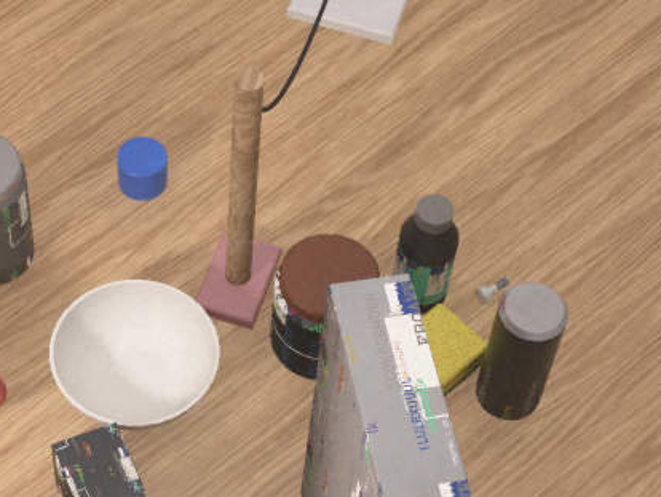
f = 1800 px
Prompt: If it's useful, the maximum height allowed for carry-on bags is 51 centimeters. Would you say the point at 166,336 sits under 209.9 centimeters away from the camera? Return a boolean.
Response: True

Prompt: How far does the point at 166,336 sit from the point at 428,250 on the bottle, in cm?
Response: It comes to 22.8 centimeters.

